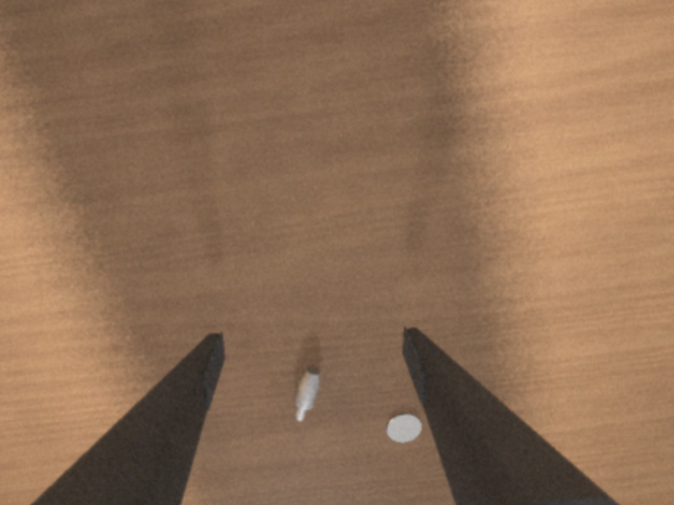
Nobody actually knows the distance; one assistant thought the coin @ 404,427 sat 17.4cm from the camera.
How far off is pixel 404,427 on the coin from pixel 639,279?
~14.5cm.
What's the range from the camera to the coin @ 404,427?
~23.3cm.
